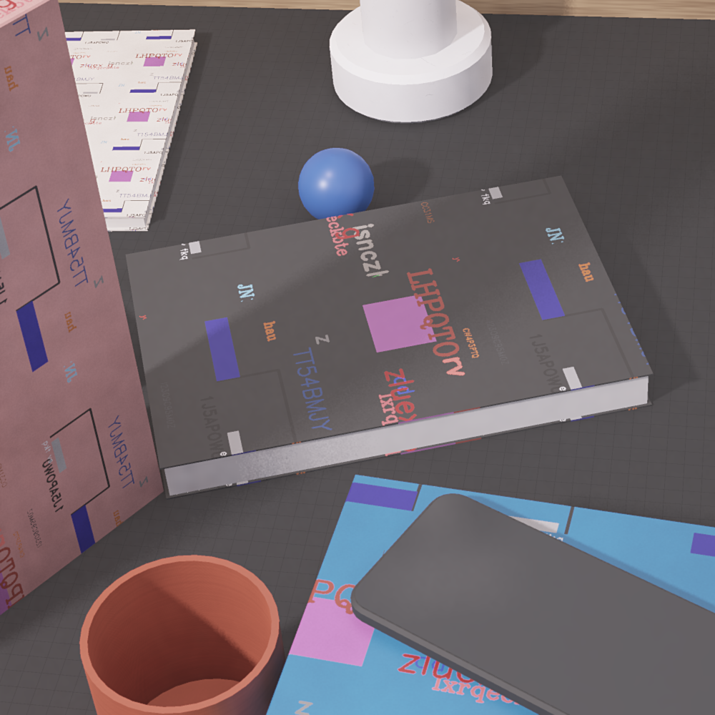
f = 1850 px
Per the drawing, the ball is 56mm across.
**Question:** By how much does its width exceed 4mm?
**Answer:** That comes to 52mm.

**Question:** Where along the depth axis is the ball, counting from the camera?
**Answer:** The camera is 1379mm from the ball.

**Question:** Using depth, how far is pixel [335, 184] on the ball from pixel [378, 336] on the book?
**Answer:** It comes to 157mm.

